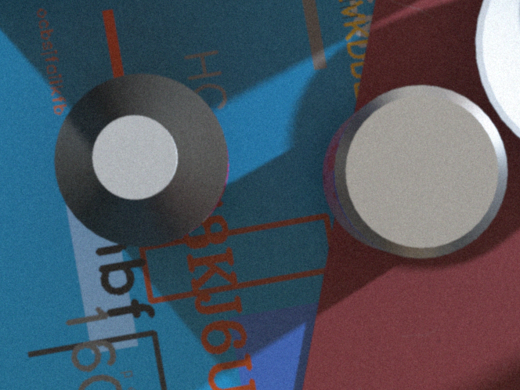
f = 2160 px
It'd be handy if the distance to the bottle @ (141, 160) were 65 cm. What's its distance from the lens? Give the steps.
Actual size ~ 6.6 cm
Edges: (63, 198), (218, 121)
Size in the image = sqrt((218 - 63)**2 + (198 - 121)**2) = 173 px
Depth = focal length * actual size / size in the image = 2160 * 6.6 / 173 = 82.4 cm
